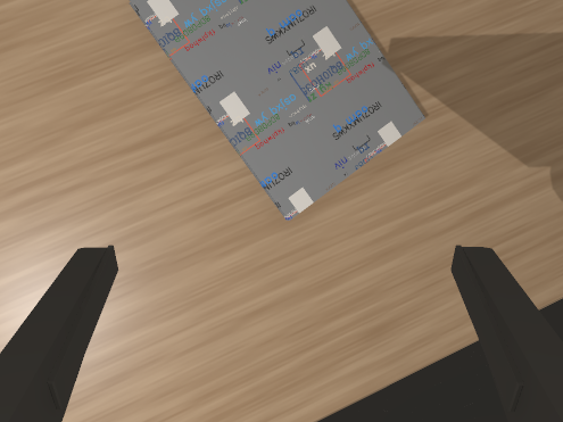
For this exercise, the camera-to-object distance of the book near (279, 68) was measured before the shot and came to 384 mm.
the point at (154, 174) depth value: 378 mm
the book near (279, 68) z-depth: 384 mm
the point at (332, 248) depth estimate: 400 mm
